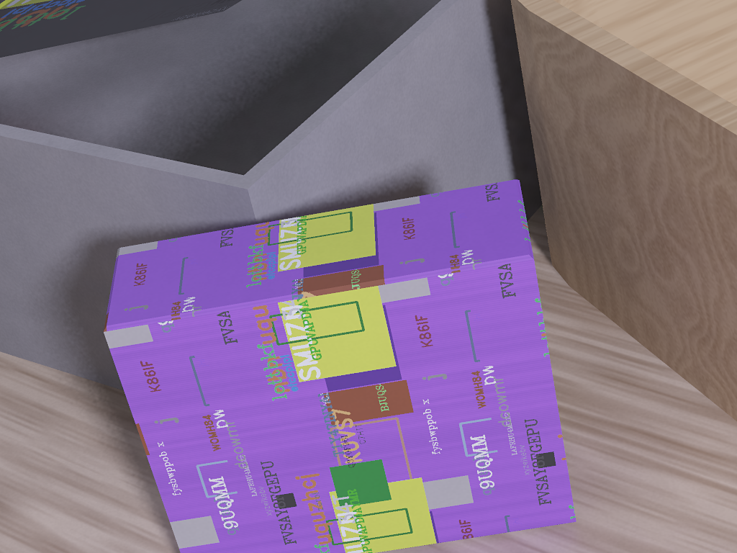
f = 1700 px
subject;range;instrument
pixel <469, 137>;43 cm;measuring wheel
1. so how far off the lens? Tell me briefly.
Depth: 43 cm.
